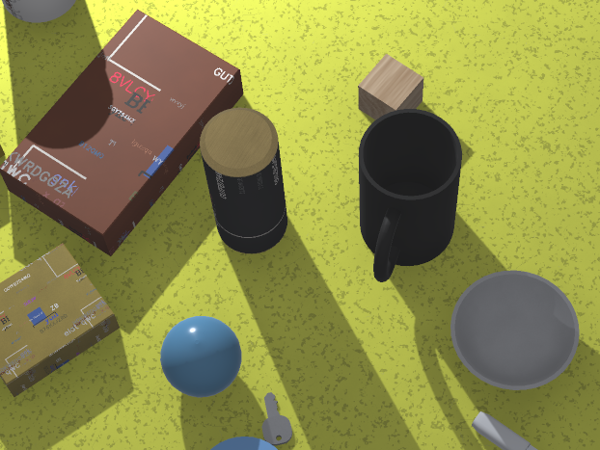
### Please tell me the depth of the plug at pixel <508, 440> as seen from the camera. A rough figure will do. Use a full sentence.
In camera coordinates, the plug at pixel <508, 440> has a depth of 106 cm.

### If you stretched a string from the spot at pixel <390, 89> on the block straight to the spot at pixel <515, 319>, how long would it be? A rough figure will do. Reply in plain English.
Straight-line distance, the spot at pixel <390, 89> on the block to the spot at pixel <515, 319>: 20 cm.

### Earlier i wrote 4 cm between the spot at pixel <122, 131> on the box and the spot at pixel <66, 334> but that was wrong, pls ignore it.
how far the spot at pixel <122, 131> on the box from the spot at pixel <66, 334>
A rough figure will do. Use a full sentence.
Between the spot at pixel <122, 131> on the box and the spot at pixel <66, 334>, the distance is 16 cm.

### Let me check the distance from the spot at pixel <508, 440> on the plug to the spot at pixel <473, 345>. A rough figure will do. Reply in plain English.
Straight-line distance, the spot at pixel <508, 440> on the plug to the spot at pixel <473, 345>: 8 cm.

